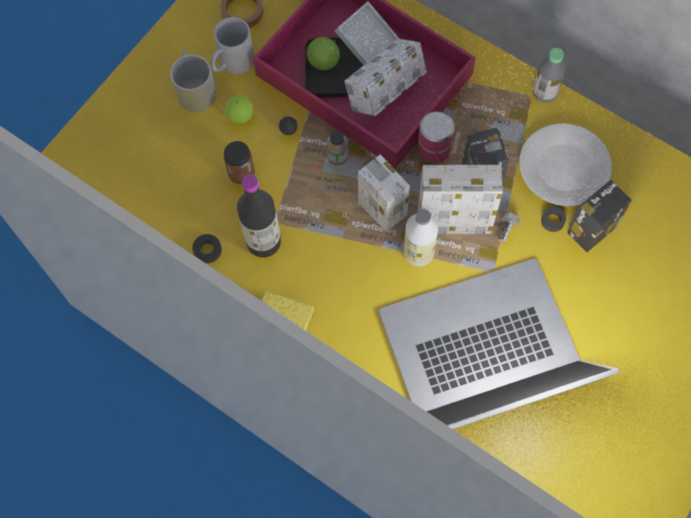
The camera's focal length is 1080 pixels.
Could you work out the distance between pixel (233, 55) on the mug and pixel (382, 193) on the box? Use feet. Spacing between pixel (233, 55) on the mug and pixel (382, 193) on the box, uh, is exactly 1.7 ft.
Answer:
1.7 ft.
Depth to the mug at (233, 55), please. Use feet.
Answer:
About 8.1 ft.
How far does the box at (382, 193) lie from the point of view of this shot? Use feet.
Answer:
About 7.4 ft.
